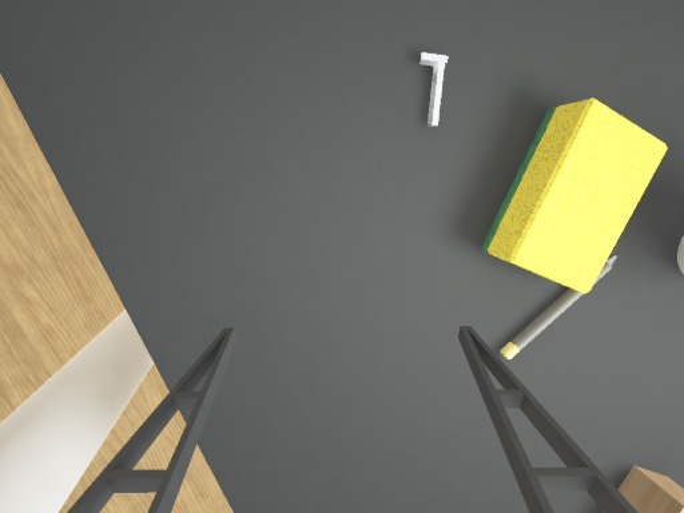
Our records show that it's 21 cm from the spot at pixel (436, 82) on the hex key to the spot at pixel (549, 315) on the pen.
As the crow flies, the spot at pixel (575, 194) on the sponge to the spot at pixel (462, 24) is 14 cm.
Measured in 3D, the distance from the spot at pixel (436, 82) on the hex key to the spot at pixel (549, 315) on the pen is 21 cm.
